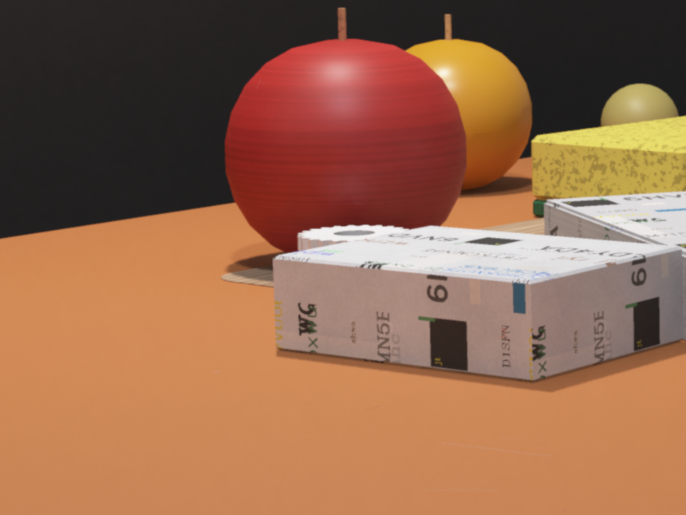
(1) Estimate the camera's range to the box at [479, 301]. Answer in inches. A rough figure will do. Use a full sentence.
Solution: The box at [479, 301] is at a depth of 26 inches.
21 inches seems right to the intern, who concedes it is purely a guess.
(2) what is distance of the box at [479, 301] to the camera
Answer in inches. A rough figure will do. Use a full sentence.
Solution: The box at [479, 301] sits 26 inches from the camera.
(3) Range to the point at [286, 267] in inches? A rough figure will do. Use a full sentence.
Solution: The point at [286, 267] is at a depth of 27 inches.
